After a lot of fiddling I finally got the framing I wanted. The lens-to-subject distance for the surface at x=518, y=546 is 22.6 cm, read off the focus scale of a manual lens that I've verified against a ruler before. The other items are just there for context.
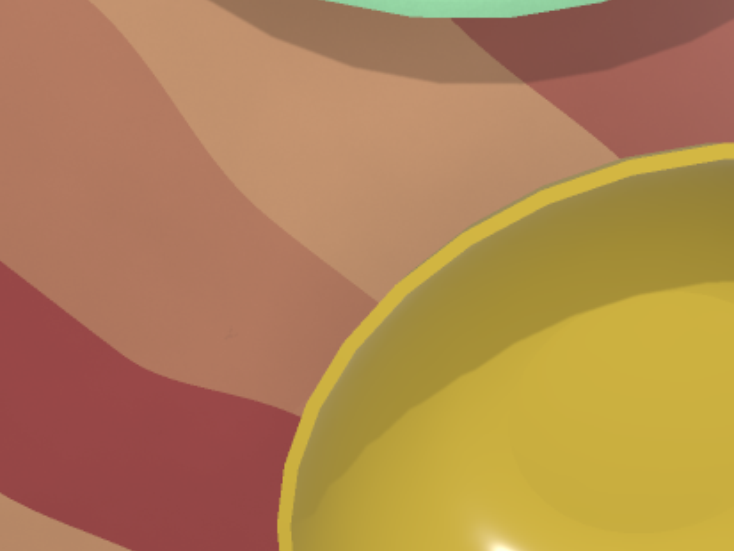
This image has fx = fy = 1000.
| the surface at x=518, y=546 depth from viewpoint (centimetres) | 22.6 |
